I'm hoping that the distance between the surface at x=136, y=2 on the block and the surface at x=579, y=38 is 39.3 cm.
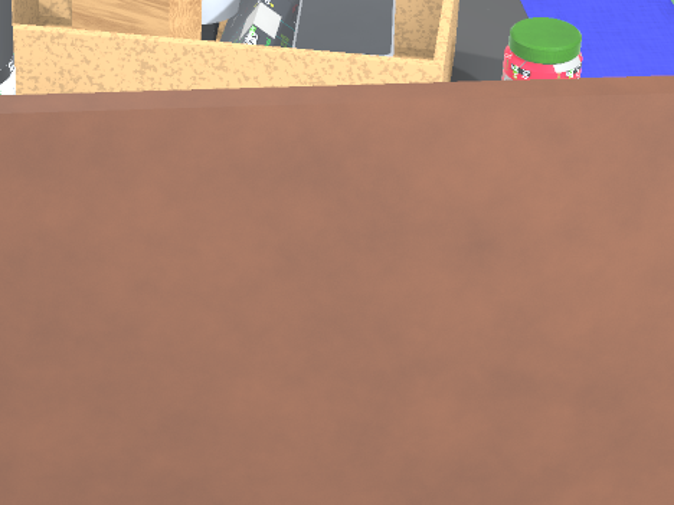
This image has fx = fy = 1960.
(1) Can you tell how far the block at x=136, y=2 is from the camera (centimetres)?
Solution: 154.6
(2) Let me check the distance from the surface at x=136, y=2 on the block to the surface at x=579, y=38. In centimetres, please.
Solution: 34.8
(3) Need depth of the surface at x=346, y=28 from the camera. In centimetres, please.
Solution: 153.5
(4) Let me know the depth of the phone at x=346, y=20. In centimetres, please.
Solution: 155.1
